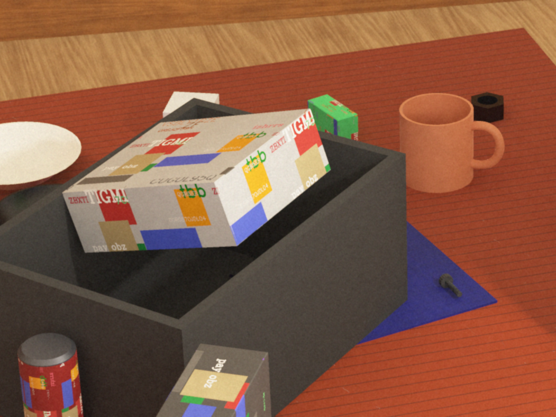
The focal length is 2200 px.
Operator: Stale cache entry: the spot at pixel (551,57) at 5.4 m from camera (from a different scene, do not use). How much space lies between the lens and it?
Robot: about 4.54 m
